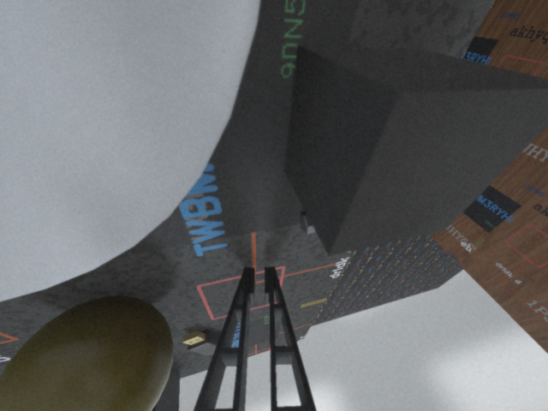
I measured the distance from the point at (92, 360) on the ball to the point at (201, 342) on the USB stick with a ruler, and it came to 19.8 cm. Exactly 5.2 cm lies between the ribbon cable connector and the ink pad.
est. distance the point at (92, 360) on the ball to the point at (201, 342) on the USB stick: 19.8 cm
